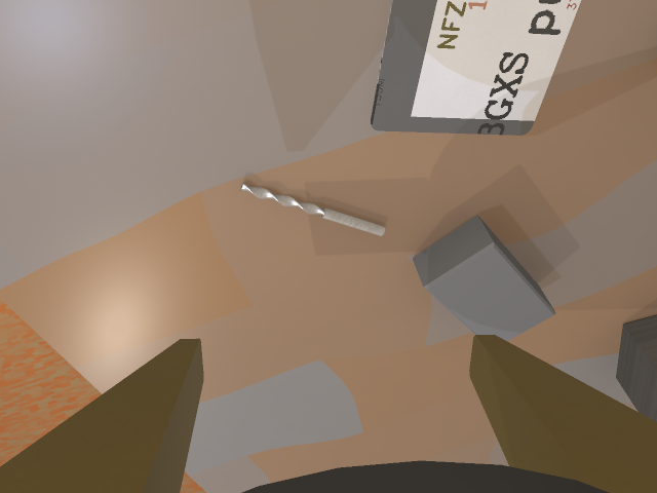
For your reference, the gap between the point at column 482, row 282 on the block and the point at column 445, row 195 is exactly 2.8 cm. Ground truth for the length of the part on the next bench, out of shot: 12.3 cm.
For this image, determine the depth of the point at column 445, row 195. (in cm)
~15.7 cm
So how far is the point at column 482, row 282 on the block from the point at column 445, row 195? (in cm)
2.8 cm
